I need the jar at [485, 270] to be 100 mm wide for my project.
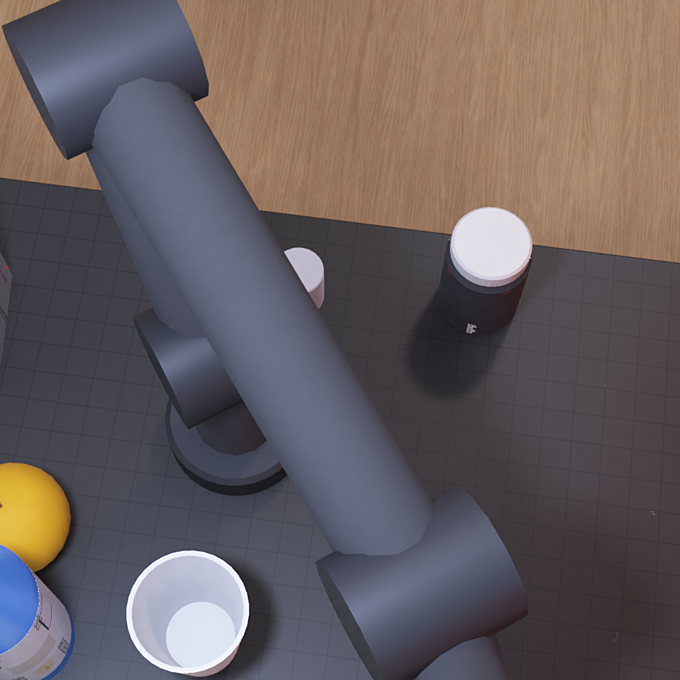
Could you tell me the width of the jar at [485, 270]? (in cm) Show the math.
Distance ≈ 96.7 cm
Opposite edges: (443, 262), (526, 279)
Size in pixels = √((526 - 443)² + (279 - 262)²) = 85 px
Focal length ≈ 1380 px
Actual size = distance × size in pixels / focal length = 96.7 × 85 / 1380 = 6.0 cm
